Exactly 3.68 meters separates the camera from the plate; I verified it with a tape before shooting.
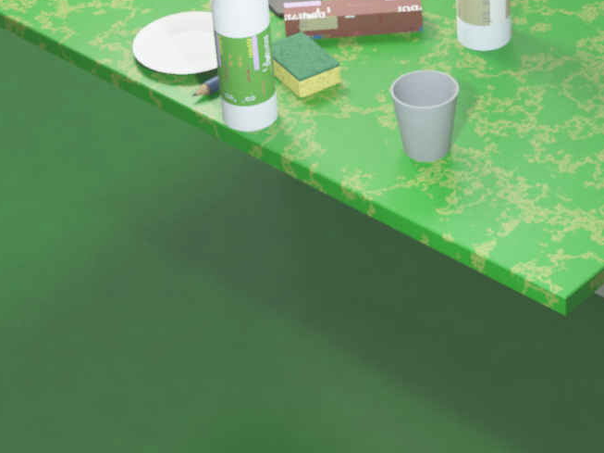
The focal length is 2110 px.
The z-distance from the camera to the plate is 3.68 meters.
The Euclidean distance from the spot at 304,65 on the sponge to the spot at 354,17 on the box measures 0.17 meters.
